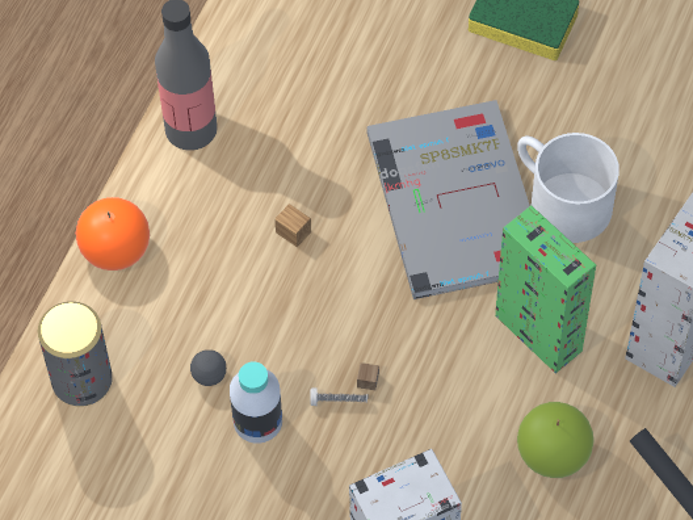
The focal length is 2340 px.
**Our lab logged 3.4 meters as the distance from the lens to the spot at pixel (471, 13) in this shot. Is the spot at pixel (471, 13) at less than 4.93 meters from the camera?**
yes

